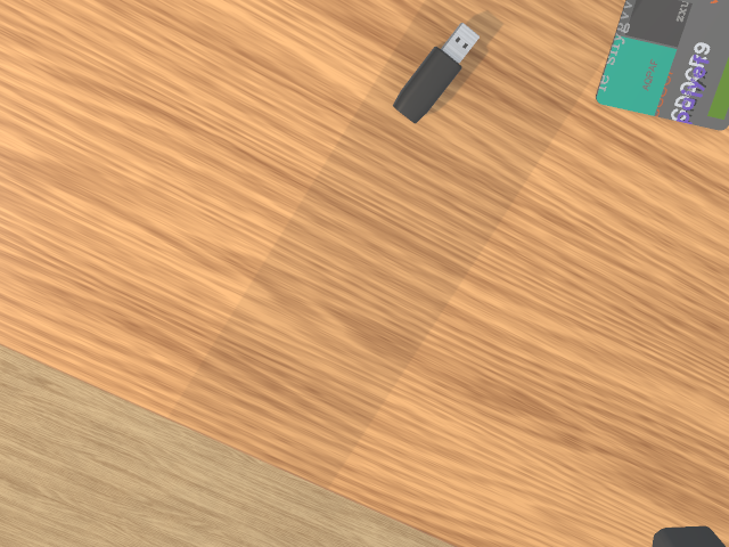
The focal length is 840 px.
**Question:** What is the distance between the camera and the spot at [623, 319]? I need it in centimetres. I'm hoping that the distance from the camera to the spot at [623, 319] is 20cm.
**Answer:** About 35.6cm

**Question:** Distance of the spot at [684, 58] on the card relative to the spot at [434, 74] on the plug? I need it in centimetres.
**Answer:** About 9.6cm

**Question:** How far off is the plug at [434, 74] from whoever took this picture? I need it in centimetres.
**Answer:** About 30.6cm

